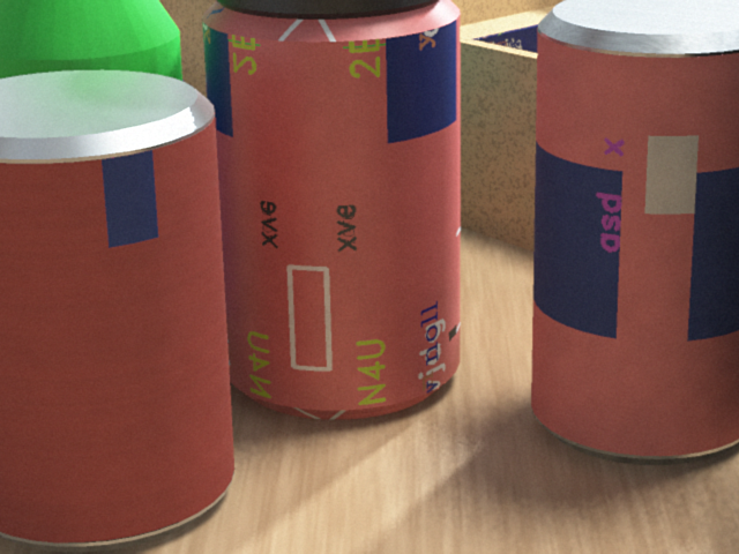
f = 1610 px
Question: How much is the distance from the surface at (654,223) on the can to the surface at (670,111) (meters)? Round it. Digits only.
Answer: 0.03

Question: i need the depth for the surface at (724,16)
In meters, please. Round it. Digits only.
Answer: 0.42

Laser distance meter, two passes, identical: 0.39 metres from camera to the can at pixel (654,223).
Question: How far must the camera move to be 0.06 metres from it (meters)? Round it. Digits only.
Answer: 0.33

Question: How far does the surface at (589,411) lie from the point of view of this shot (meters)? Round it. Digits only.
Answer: 0.41

